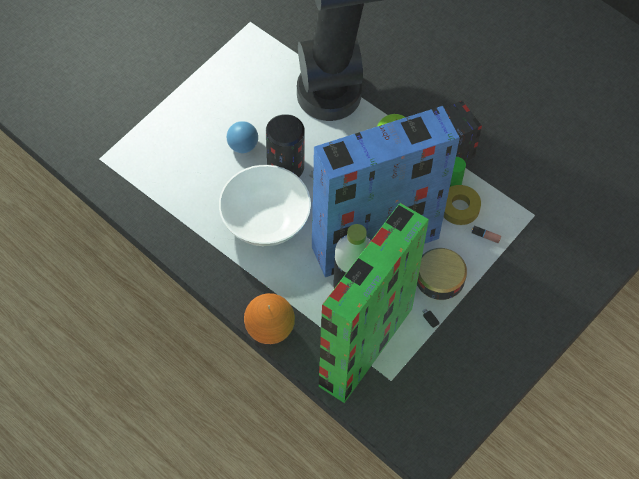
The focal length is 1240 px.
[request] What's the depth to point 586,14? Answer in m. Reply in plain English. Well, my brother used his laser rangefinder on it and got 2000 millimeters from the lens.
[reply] 2 metres from the camera.
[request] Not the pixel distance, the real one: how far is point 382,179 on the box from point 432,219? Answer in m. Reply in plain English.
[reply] Straight line: 0.18 metres.
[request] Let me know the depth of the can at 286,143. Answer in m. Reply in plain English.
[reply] The camera is 1.75 metres from the can at 286,143.
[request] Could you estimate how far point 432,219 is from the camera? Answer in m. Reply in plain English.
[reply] The depth is 1.73 metres.
